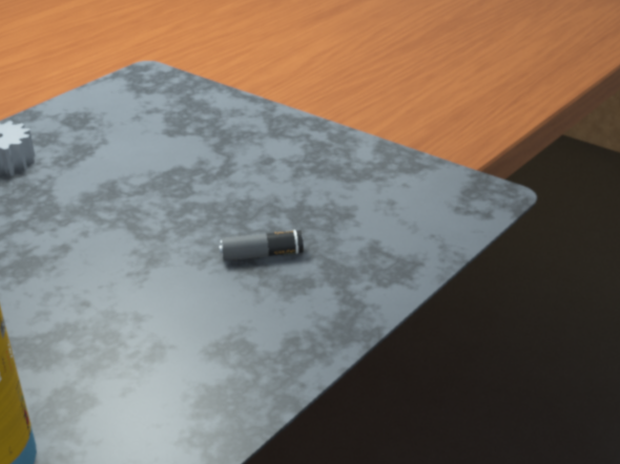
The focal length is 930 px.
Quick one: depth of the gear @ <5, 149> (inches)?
25.9 inches
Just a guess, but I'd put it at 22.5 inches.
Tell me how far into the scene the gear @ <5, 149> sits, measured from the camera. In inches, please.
25.9 inches
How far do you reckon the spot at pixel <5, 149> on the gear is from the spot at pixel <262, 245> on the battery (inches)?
8.5 inches
